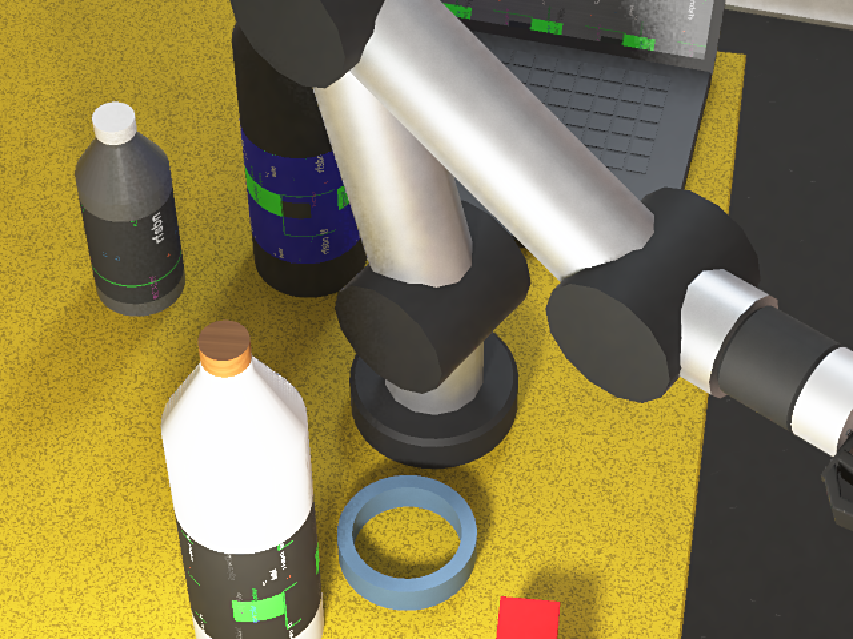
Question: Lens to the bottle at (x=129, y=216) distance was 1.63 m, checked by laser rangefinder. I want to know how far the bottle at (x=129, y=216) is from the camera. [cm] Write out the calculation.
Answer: Distance = 163.0 cm (from the question)
So the depth is 163.0 cm.
